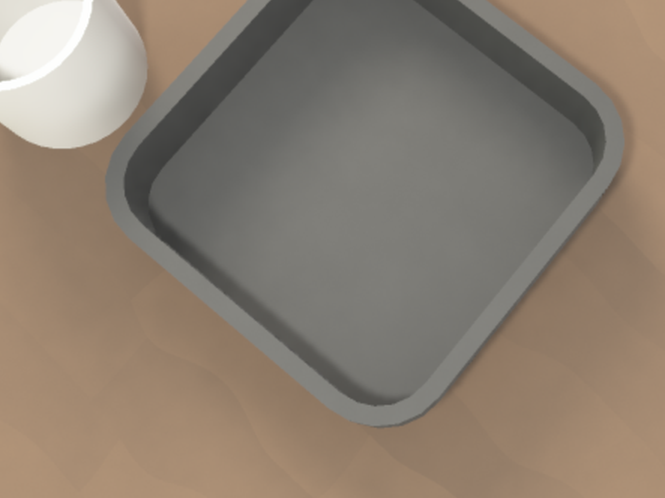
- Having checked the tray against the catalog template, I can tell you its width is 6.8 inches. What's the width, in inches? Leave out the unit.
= 6.8
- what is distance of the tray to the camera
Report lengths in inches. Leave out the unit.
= 21.8
